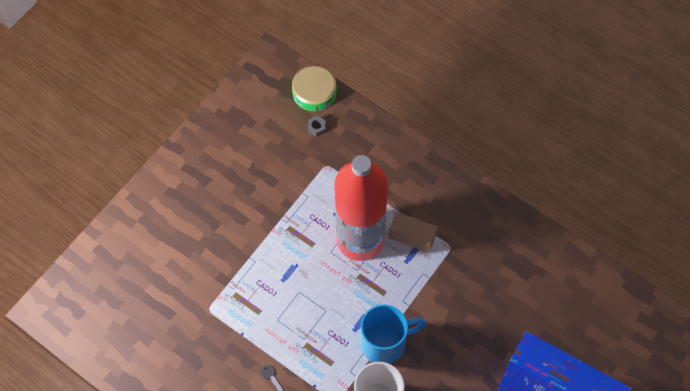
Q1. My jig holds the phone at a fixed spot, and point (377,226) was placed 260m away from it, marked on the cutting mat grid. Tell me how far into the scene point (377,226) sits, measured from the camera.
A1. I think there's been a mix-up: it looks like 1.94m, not 260m.

